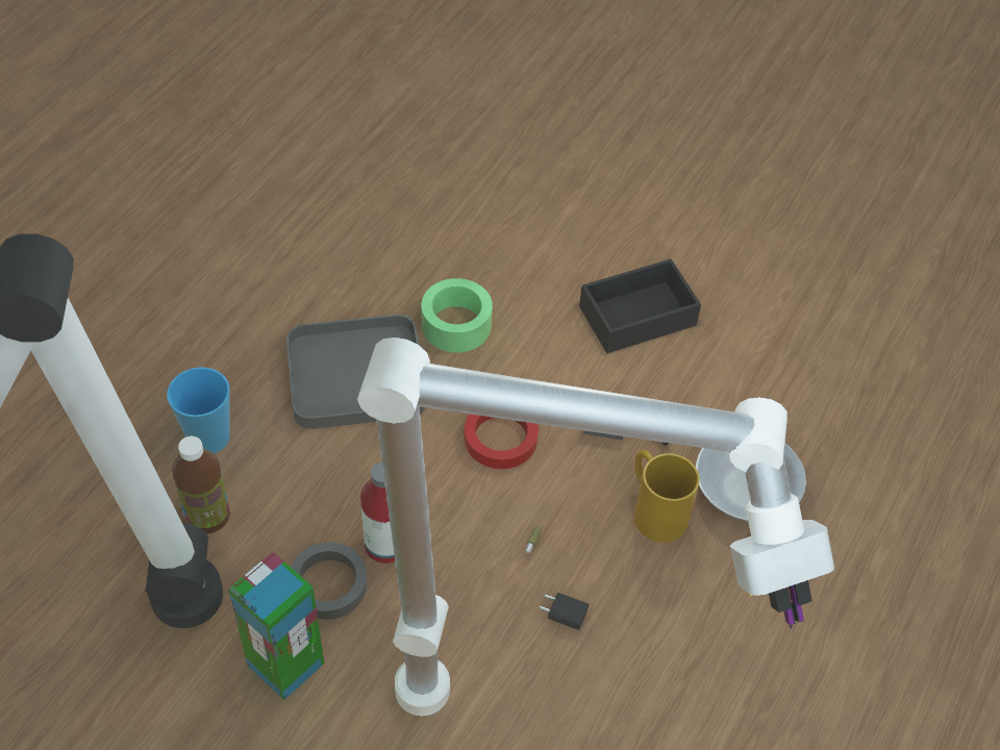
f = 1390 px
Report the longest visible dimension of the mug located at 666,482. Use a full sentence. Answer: The span of the mug located at 666,482 along its longest direction is 12 centimeters.
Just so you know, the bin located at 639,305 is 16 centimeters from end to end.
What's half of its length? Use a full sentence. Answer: It works out to 8 centimeters.
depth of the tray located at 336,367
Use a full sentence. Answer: The distance between the lens and the tray located at 336,367 is 197 centimeters.
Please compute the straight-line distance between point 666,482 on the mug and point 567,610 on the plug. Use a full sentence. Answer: The segment joining point 666,482 on the mug and point 567,610 on the plug has a length of 23 centimeters.
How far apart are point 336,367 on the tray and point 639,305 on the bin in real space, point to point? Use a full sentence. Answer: Between point 336,367 on the tray and point 639,305 on the bin, the distance is 45 centimeters.
